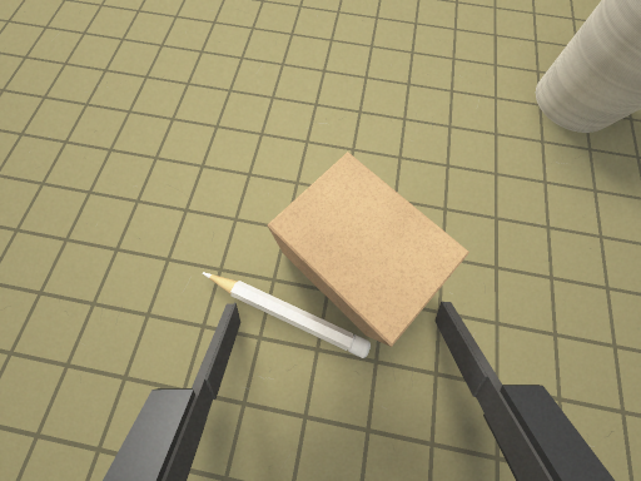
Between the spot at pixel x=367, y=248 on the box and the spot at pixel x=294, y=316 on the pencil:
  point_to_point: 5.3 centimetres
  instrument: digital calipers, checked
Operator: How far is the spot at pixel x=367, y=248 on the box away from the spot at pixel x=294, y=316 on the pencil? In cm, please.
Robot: 5.3 cm.
